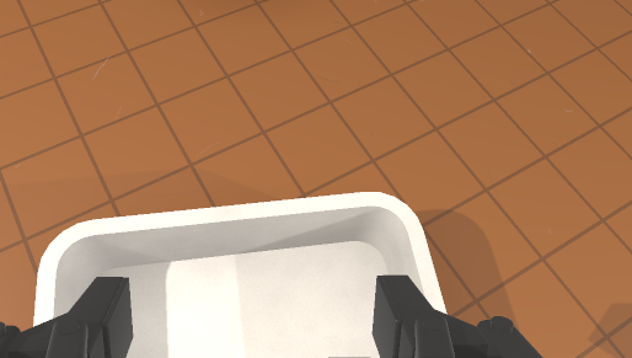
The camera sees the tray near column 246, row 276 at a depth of 10.5 in.
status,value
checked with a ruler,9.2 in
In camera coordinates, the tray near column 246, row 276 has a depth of 9.2 in.
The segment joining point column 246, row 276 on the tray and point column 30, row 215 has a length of 4 in.
